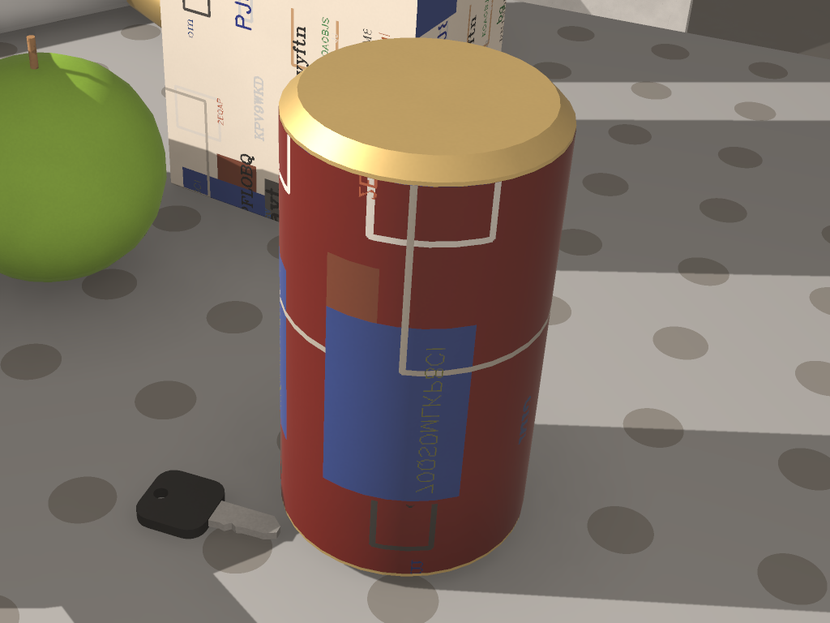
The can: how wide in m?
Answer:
0.06 m
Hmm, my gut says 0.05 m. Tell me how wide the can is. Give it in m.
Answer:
0.06 m
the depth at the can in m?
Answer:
0.28 m
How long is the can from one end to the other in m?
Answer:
0.13 m
